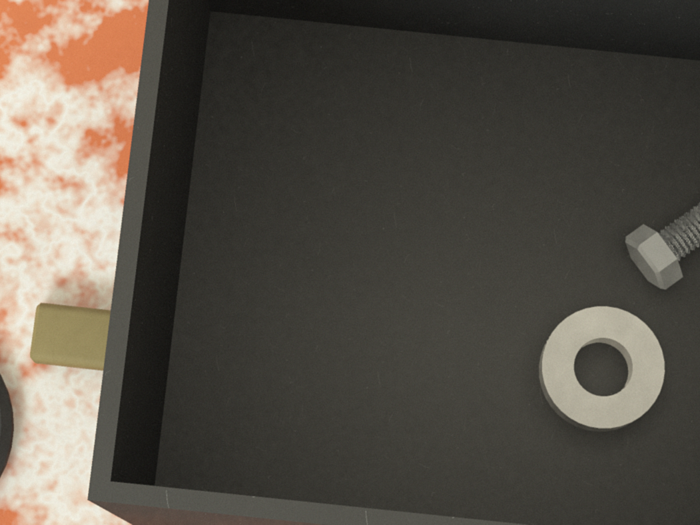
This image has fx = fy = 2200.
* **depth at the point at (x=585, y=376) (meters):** 1.207
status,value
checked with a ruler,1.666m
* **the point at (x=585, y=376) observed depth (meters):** 1.666
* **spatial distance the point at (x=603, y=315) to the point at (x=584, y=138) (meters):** 0.144
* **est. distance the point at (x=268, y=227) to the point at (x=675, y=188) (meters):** 0.314
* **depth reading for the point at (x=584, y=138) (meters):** 1.697
